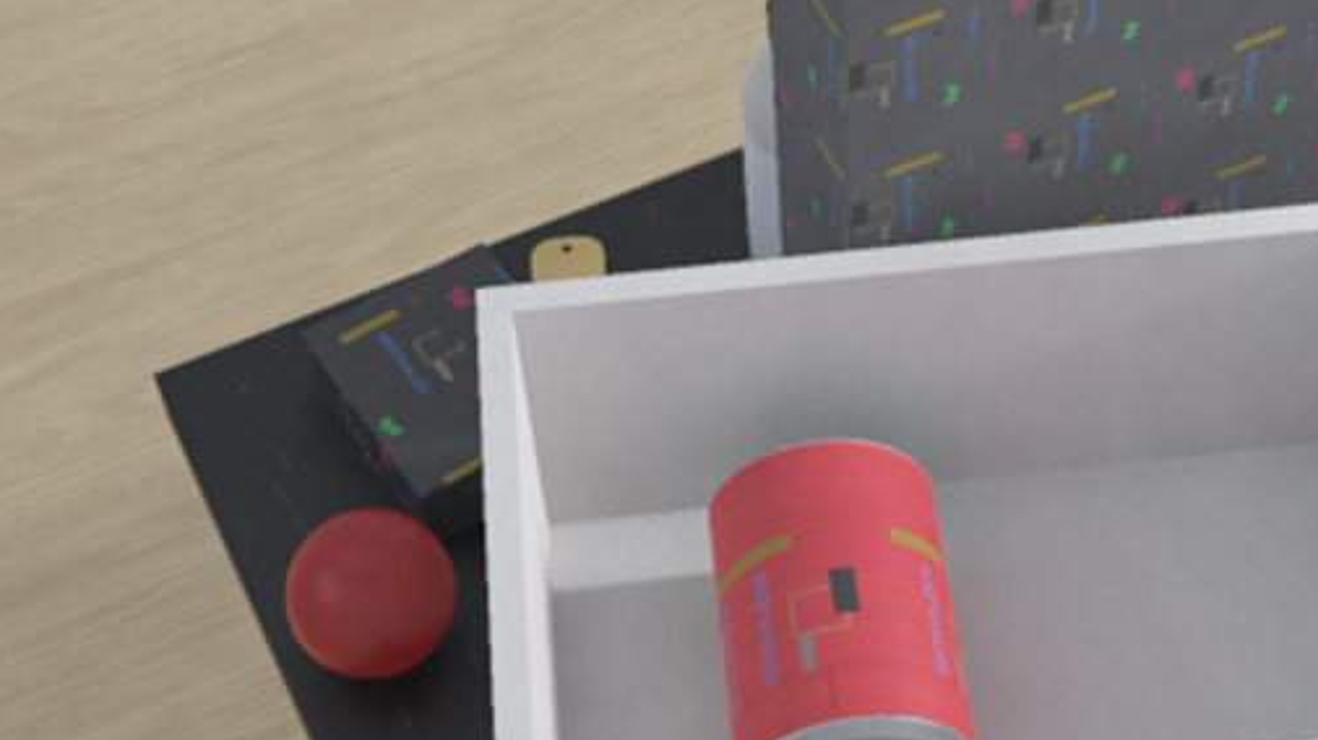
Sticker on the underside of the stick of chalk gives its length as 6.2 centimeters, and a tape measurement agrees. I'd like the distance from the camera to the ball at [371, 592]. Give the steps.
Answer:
Actual span ~ 5.3 cm
Edges: (287, 592), (454, 592)
Span in pixels = 454 - 287 = 167 px
Focal length ~ 2720 px
Depth = focal length * actual span / span in pixels = 2720 * 5.3 / 167 = 86.3 cm
